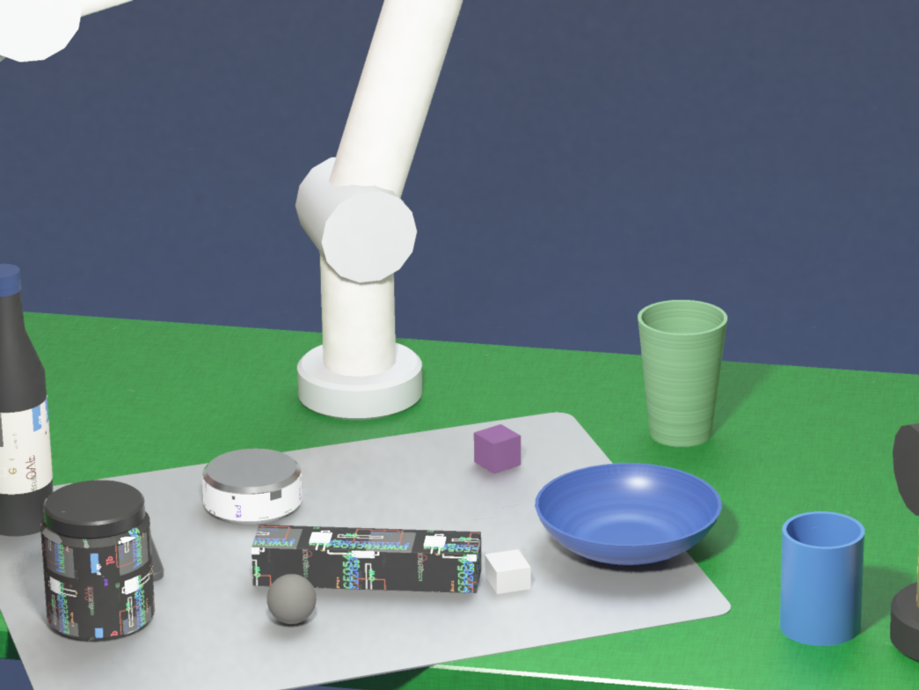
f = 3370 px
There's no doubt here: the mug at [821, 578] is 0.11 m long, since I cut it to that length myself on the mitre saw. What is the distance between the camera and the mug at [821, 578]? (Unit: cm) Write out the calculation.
True size = 11.0 cm (from the question)
Endpoints: (820, 645), (823, 512)
Apparent size = √((823 − 820)² + (645 − 512)²) = 133 px
Distance = focal length × true size / apparent size = 3370 × 11.0 / 133 = 278.7 cm
